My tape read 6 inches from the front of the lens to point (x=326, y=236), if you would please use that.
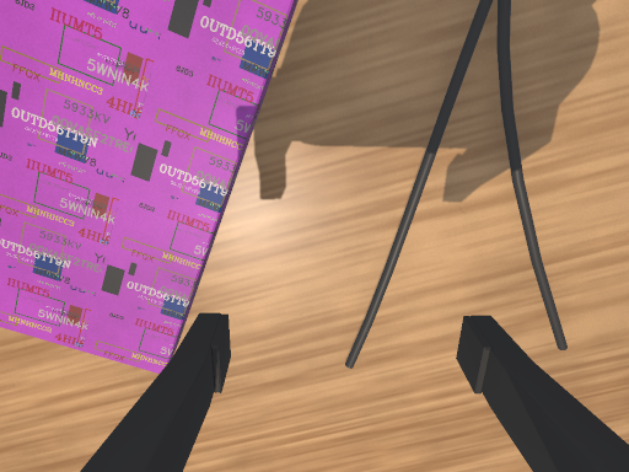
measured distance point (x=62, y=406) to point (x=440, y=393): 6.4 inches
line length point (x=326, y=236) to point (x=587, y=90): 3.9 inches
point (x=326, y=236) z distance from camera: 6 inches
